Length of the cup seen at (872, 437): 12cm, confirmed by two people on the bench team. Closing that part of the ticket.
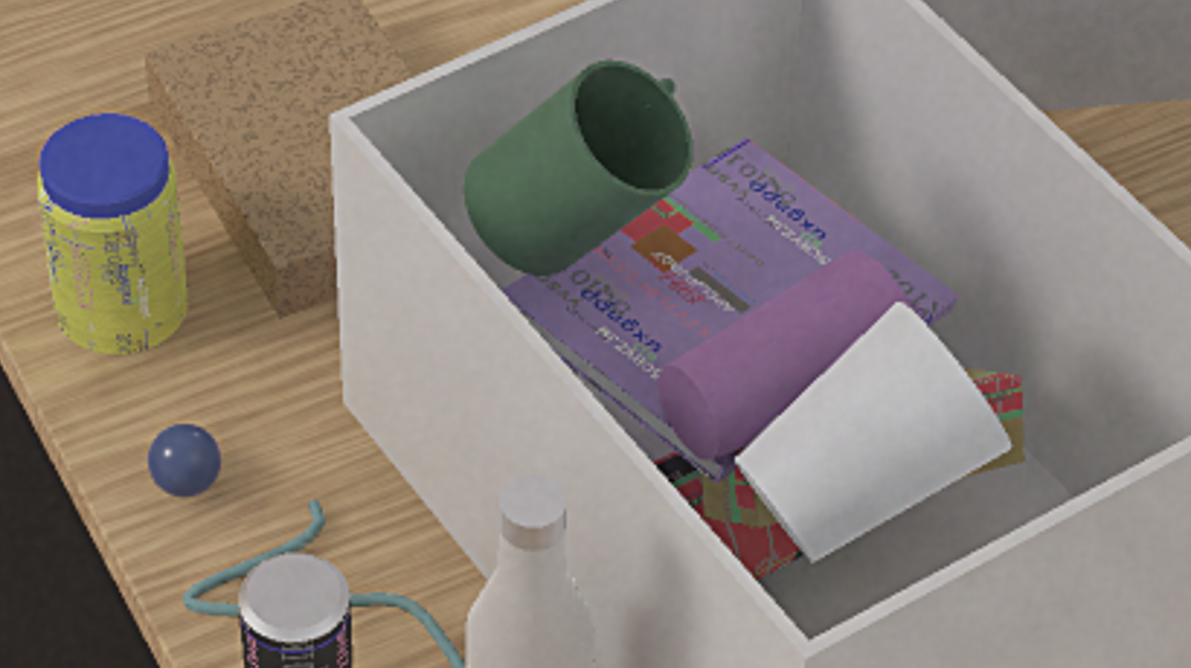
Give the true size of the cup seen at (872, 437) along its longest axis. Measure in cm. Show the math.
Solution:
True size ≈ 12.0 cm (as stated)
No estimate is needed, so the answer is 12.0 cm.
